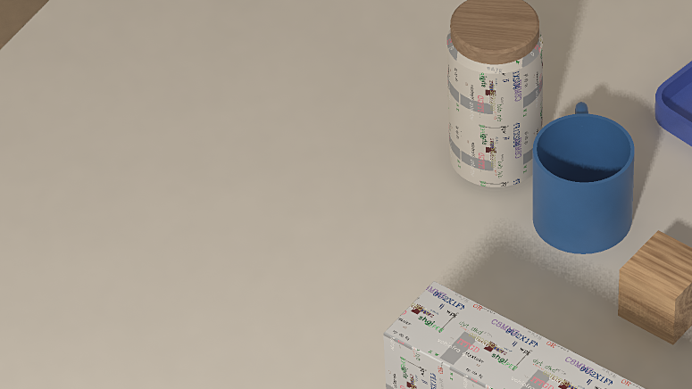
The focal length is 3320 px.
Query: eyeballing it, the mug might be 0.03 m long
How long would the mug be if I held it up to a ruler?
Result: 0.12 m
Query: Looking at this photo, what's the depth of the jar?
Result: 2.56 m
